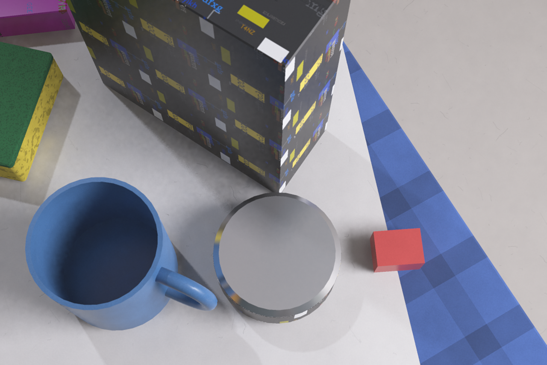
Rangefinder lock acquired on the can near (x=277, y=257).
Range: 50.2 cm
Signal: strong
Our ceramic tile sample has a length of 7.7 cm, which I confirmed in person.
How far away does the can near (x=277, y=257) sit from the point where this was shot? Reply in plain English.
The depth is 50.2 cm.

